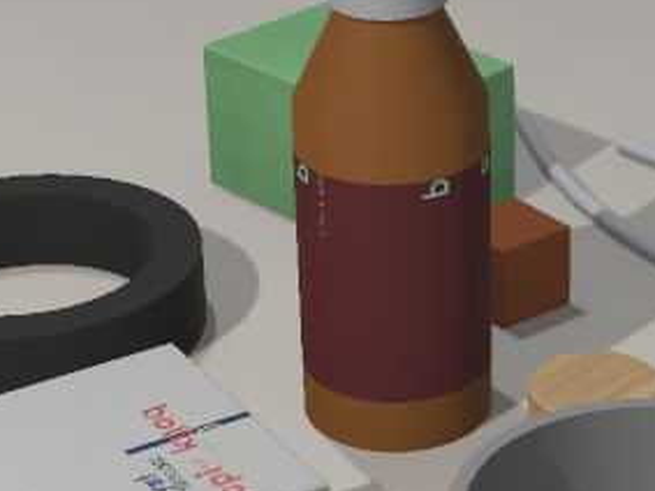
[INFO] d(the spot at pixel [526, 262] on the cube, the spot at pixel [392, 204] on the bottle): 9.5 cm
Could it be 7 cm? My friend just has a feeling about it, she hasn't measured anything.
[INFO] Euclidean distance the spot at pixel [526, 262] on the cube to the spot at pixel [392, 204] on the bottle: 9.5 cm
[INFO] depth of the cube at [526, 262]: 68.7 cm
